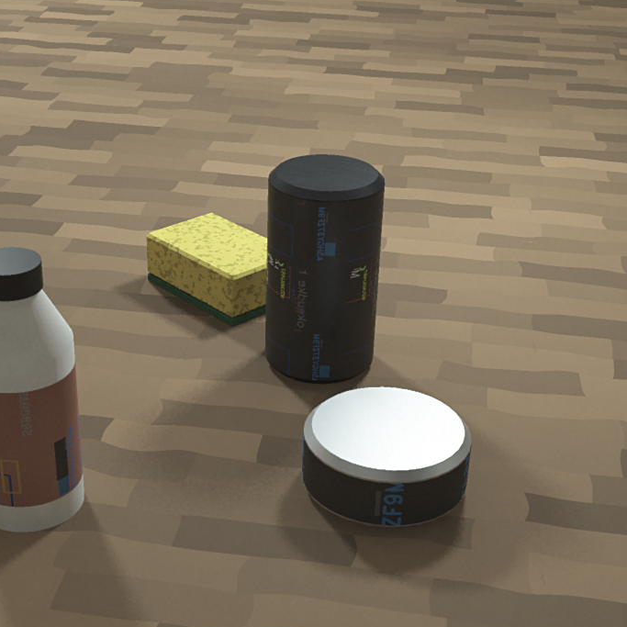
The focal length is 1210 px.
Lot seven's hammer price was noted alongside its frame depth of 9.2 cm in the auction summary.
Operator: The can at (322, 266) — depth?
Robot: About 67.4 cm.
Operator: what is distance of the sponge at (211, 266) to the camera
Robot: About 77 cm.
